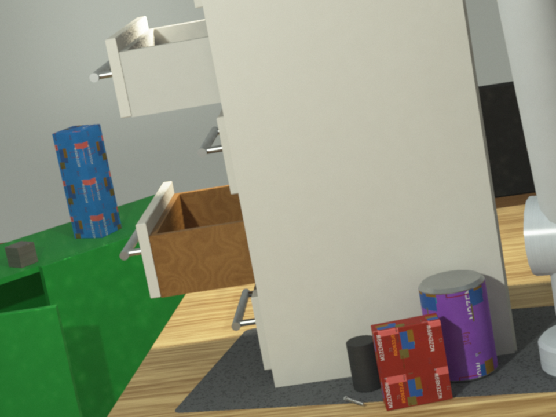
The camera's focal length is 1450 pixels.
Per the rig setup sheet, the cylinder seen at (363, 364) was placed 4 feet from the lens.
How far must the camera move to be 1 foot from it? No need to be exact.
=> 3 feet
